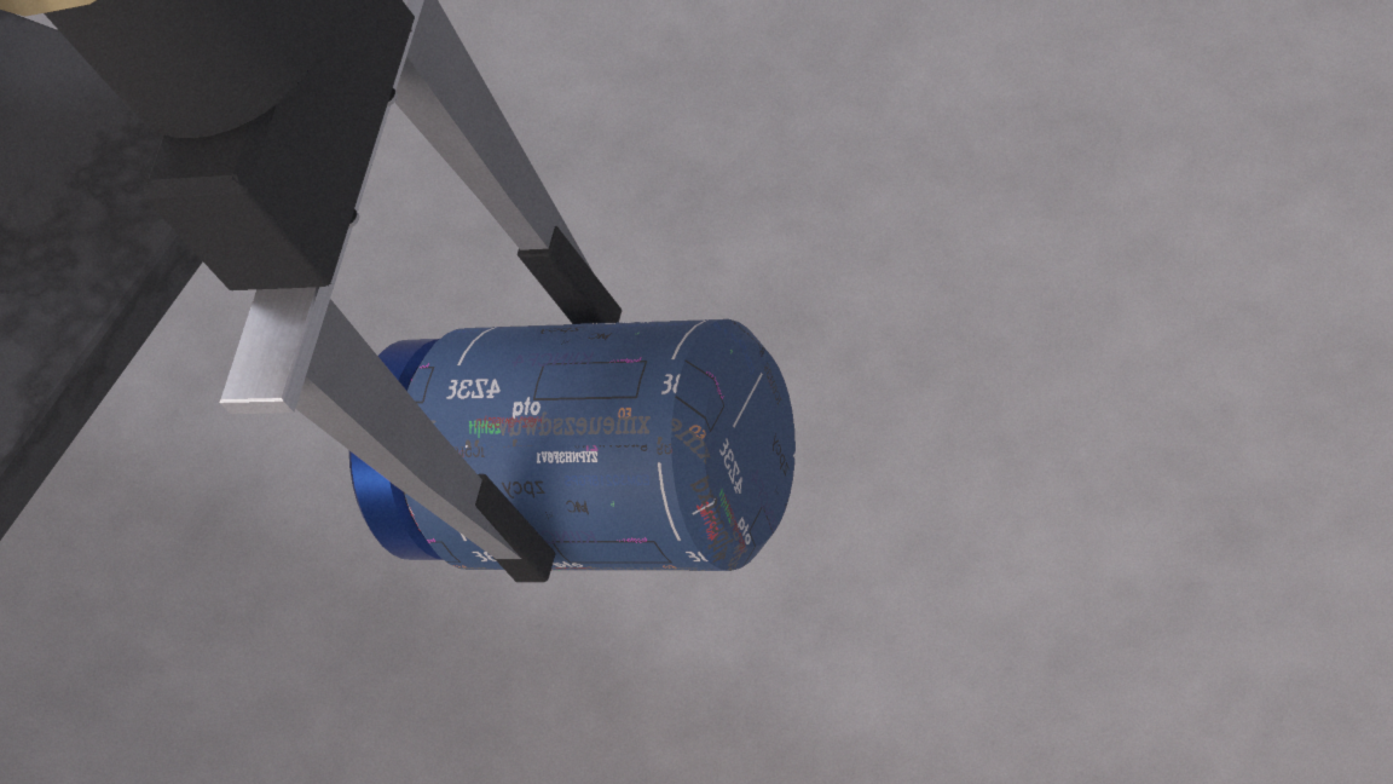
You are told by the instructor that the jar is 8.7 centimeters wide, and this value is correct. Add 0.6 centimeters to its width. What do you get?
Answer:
9.3 centimeters
